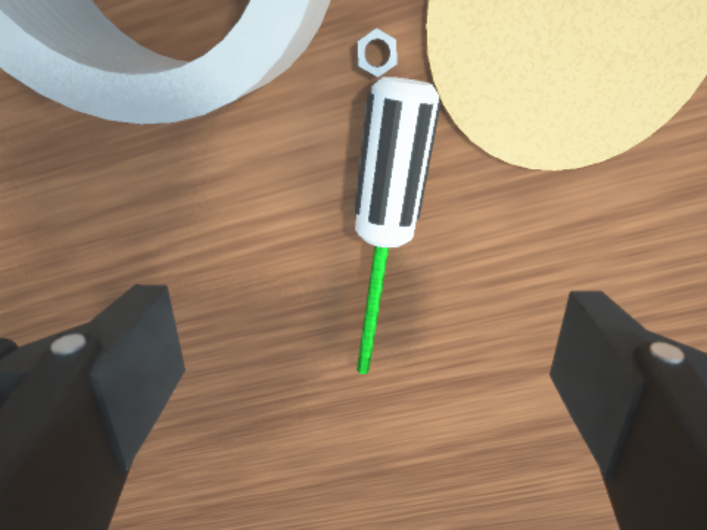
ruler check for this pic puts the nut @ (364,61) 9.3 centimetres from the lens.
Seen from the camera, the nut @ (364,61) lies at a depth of 9.3 centimetres.
